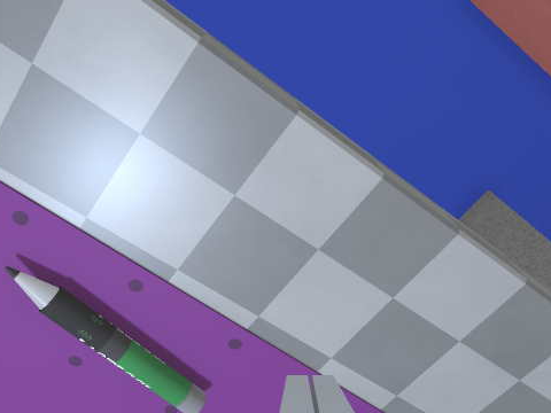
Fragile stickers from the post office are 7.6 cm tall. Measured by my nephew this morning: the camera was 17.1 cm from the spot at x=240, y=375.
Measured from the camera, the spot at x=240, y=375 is 17.1 cm away.
